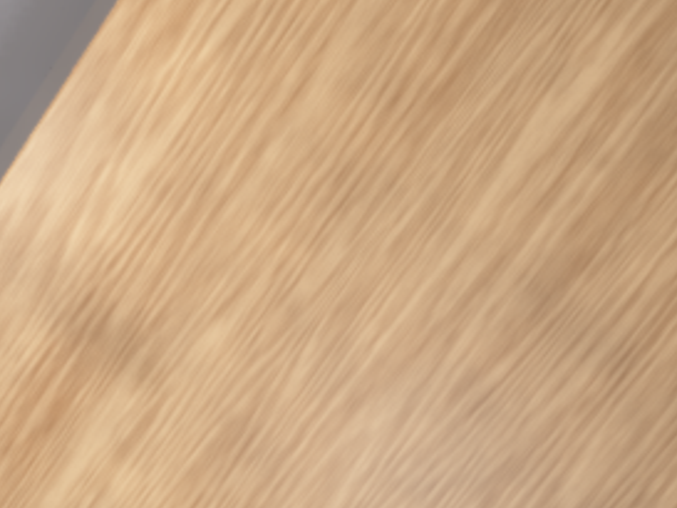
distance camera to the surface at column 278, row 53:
26.8 cm
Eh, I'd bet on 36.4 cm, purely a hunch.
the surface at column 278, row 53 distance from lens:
26.8 cm
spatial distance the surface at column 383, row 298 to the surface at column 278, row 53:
10.8 cm
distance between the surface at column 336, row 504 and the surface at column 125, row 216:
15.1 cm
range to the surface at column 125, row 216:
24.7 cm
